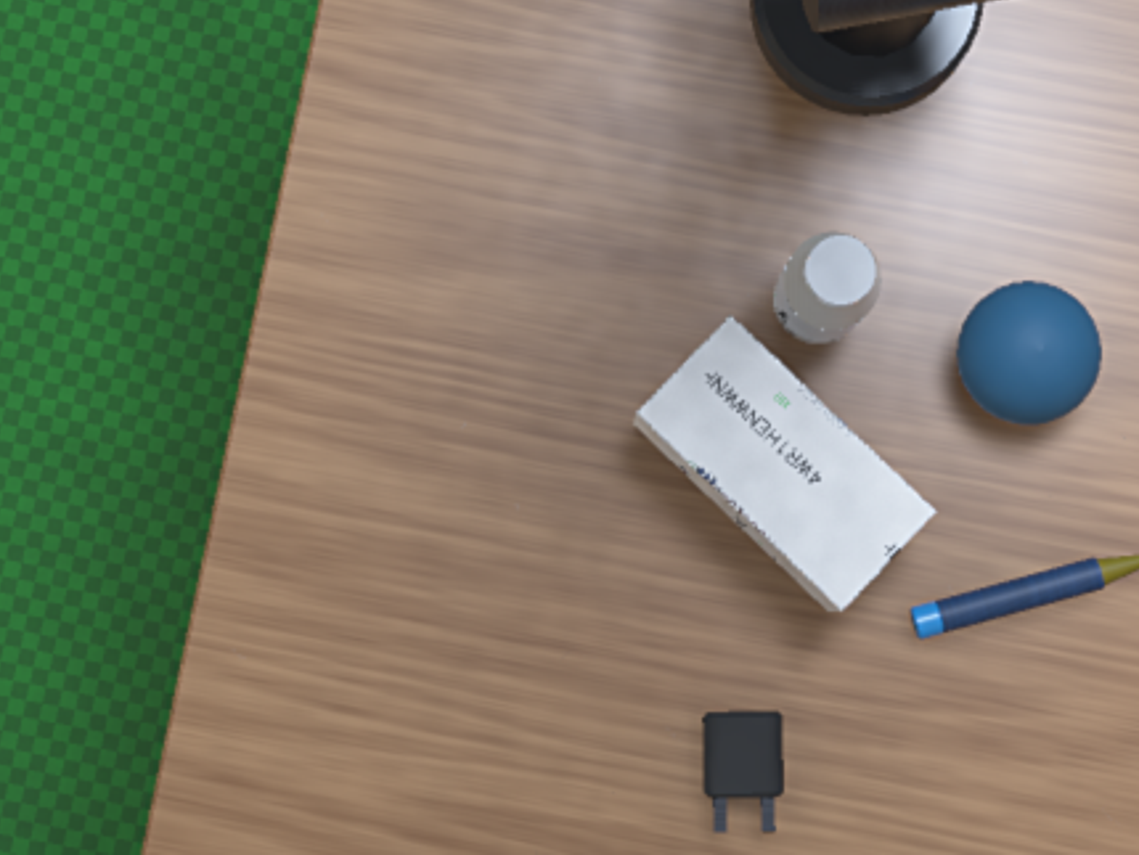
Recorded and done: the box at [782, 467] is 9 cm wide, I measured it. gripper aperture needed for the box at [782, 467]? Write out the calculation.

Real span = 9.0 cm (your figure)
No estimate is needed, so the answer is 9.0 cm.
